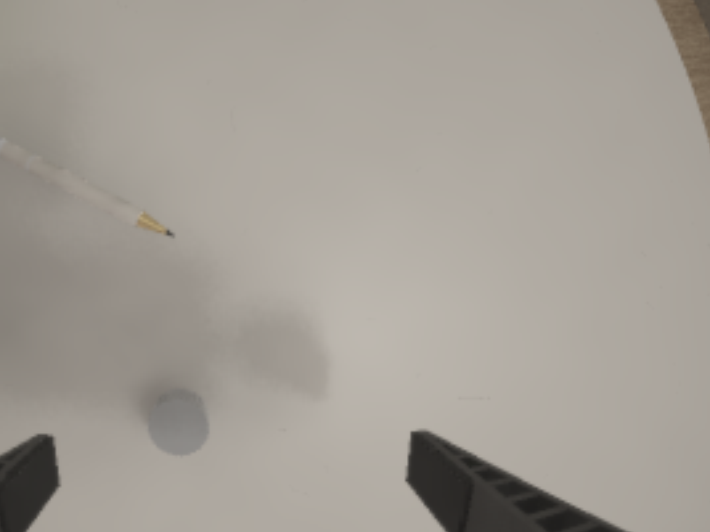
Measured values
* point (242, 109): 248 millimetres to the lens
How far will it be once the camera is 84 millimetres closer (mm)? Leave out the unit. 164
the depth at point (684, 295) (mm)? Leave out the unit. 366
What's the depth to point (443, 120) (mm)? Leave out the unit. 285
